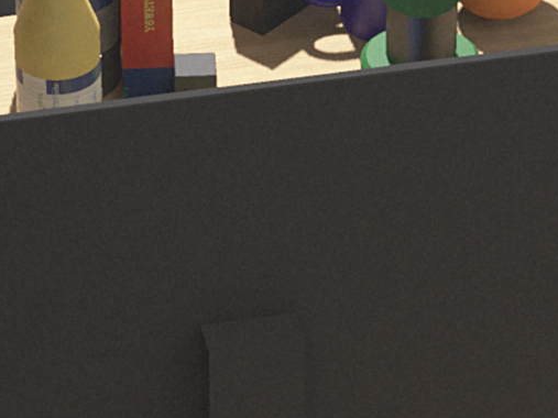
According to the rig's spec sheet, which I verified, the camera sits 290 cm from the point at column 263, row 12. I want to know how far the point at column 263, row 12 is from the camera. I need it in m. The depth is 2.9 m.
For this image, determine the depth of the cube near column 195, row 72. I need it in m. The camera is 2.82 m from the cube near column 195, row 72.
